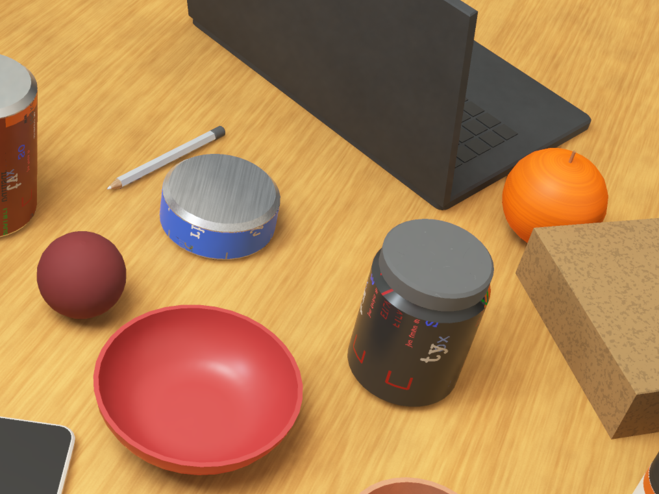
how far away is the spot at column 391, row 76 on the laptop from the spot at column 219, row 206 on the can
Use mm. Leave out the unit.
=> 162
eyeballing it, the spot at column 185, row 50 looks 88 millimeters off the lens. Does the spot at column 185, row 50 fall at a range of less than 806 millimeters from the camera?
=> no
